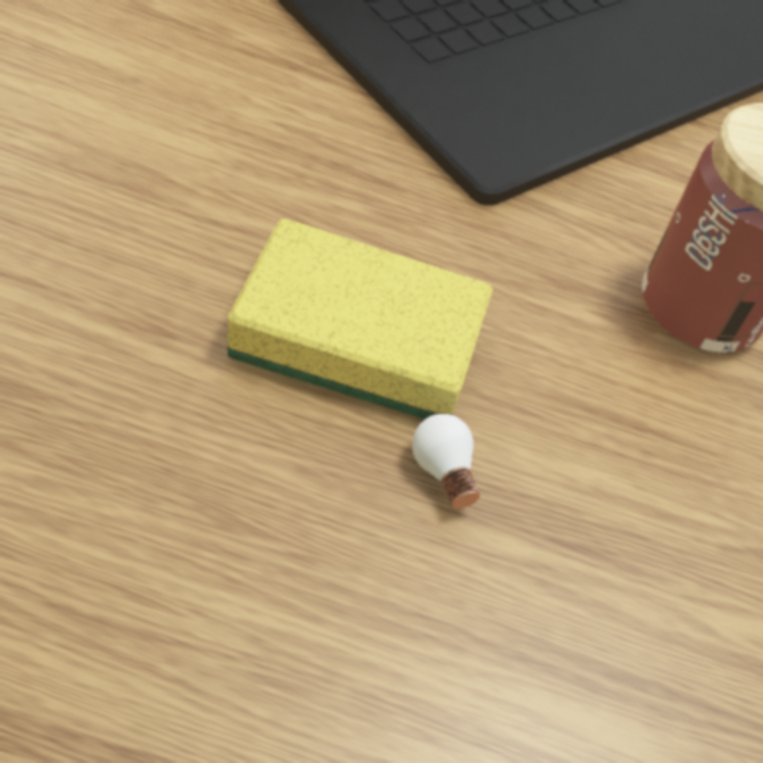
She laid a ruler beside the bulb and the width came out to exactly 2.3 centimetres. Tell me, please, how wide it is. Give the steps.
Real span ≈ 2.3 cm (as stated)
There's nothing to calculate: the width is 2.3 cm.
